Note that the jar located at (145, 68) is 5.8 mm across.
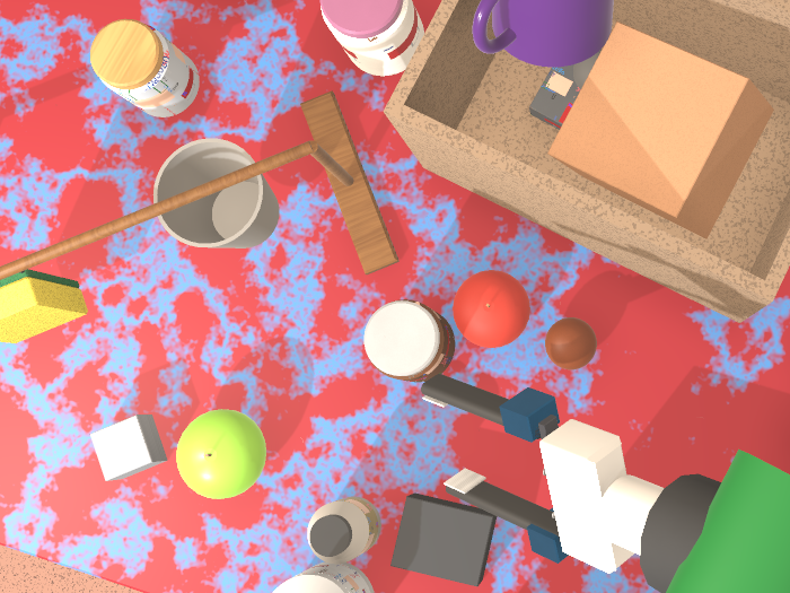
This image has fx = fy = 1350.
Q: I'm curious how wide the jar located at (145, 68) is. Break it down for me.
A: 5.8 mm can't be right, so I'll go by the picture.
Depth ≈ 109.2 cm
Edge pixels: (121, 95), (168, 40)
Span in the image = √((168 - 121)² + (95 - 40)²) = 72 px
Physical span = depth × span in the image / focal length = 109.2 × 72 / 1350 = 5.8 cm
